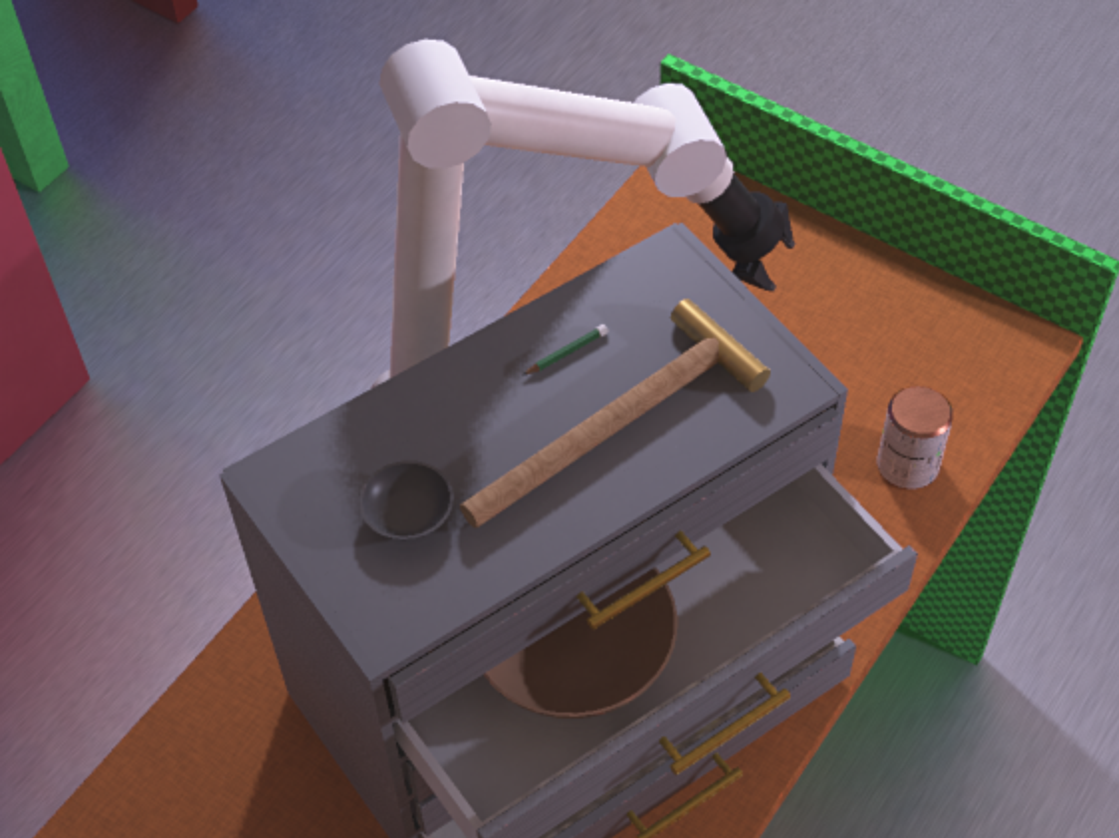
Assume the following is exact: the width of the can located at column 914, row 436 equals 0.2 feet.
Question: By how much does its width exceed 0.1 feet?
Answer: 0.1 feet

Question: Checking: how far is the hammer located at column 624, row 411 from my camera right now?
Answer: approx. 4.6 feet

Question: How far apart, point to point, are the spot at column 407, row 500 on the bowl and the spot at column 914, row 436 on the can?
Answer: approx. 1.9 feet

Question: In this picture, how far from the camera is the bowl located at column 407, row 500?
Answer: approx. 4.5 feet

